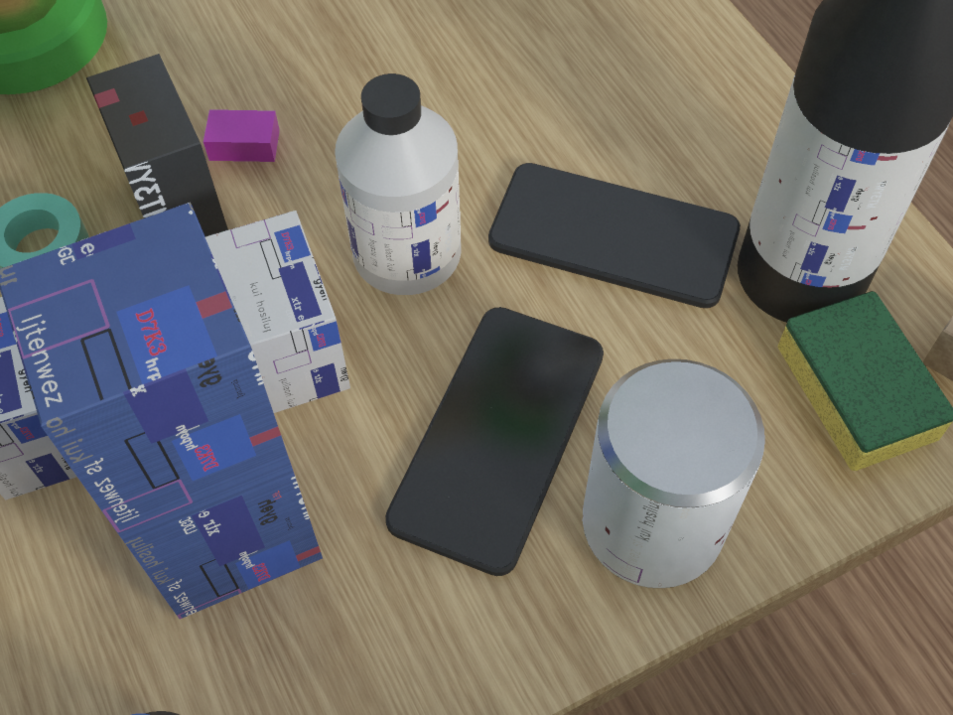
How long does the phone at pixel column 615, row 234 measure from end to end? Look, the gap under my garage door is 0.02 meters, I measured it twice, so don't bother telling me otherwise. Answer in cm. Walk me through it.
Depth ≈ 69.7 cm
Endpoints: (501, 202), (729, 264)
Apparent span = √((729 - 501)² + (264 - 202)²) = 236 px
Focal length ≈ 1170 px
Actual span = depth · apparent span / focal length = 69.7 · 236 / 1170 = 14.1 cm
